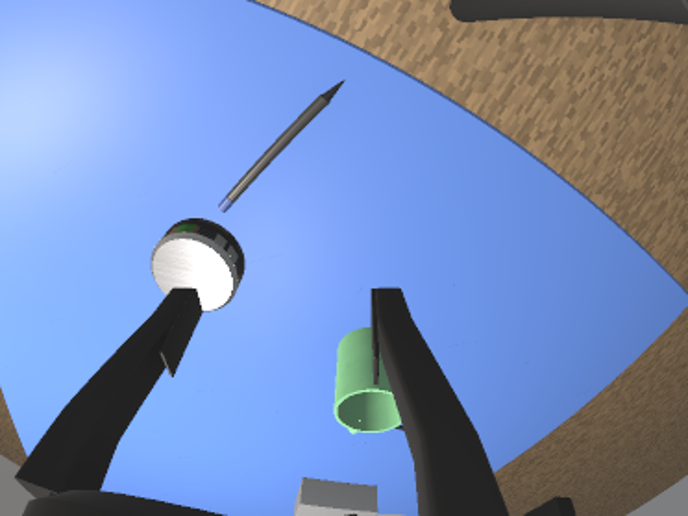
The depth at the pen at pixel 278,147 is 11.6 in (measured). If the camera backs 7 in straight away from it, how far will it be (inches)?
18.6 in.
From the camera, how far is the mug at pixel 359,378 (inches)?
13.5 in.
